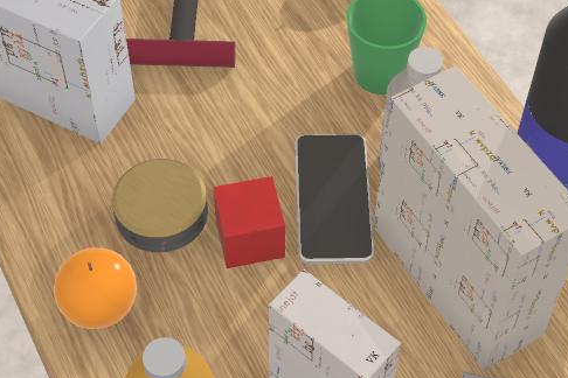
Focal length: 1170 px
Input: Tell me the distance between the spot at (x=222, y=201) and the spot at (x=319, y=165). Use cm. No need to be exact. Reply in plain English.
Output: It's about 12 cm.
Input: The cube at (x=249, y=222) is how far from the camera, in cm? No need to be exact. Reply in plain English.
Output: 102 cm or so.
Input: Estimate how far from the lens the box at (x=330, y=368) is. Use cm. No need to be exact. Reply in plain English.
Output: Roughly 85 cm.
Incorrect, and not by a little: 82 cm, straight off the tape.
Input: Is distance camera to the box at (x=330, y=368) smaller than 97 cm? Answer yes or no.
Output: yes
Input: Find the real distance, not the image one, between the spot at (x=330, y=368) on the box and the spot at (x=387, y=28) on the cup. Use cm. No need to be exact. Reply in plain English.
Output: I get 43 cm.
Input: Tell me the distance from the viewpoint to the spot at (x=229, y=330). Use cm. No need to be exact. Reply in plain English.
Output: 99 cm from the camera.
